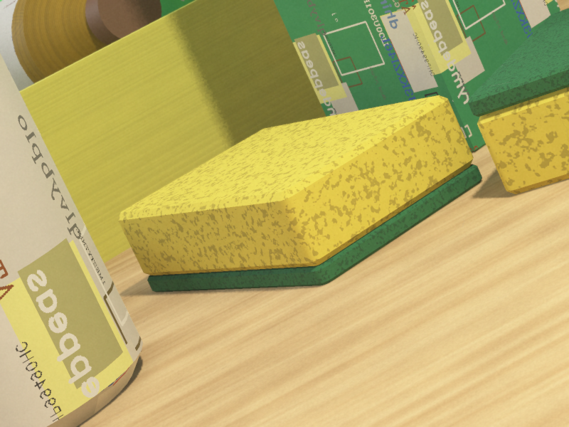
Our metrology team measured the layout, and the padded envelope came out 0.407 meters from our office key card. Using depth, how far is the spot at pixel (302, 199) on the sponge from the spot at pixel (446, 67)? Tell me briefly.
~0.1 meters

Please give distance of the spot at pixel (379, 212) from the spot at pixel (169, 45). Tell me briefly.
Straight line: 0.213 meters.

